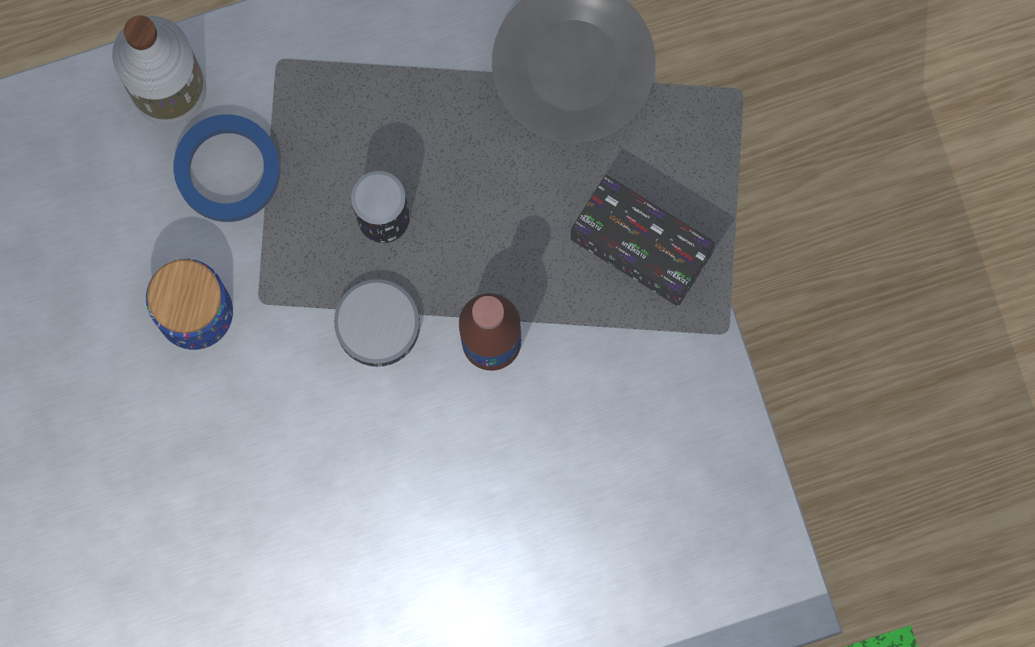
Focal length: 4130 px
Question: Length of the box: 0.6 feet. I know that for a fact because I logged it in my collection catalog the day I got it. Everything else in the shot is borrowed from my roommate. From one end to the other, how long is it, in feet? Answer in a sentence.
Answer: The true length of the box, not its pixel size, is 0.6 feet.

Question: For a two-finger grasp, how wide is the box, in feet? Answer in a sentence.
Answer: The physical width of the box comes out to 0.3 feet.

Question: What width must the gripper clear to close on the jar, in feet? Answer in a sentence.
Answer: The physical width of the jar comes out to 0.3 feet.

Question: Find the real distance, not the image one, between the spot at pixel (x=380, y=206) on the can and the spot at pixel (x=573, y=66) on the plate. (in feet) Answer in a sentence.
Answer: The distance from the spot at pixel (x=380, y=206) on the can to the spot at pixel (x=573, y=66) on the plate is 1.3 feet.

